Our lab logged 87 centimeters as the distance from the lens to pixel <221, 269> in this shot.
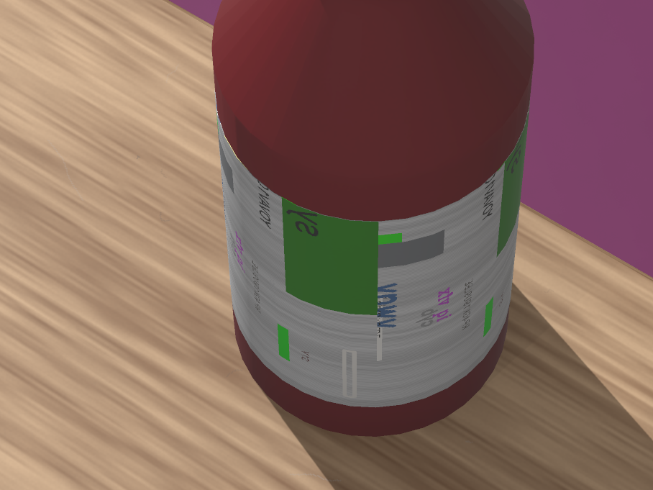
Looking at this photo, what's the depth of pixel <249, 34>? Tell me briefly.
71.4 centimeters from the camera.
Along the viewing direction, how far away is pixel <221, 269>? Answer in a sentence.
The camera is 87 centimeters from pixel <221, 269>.
